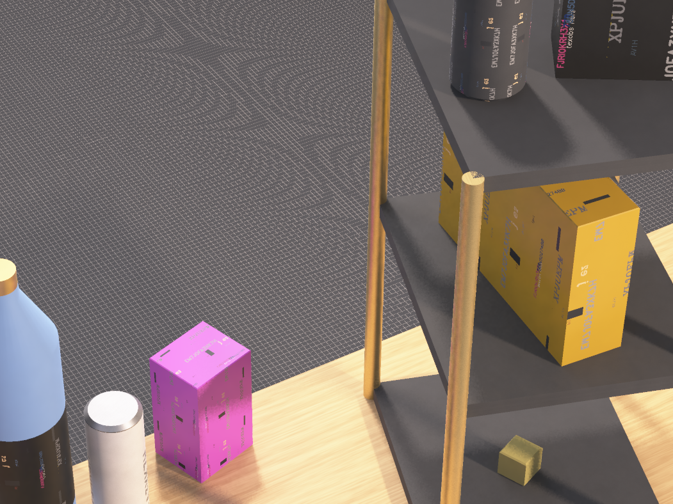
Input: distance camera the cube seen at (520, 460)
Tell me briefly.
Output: Roughly 6 feet from the viewpoint.
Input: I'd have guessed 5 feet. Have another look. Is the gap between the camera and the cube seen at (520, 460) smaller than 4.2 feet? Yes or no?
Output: no
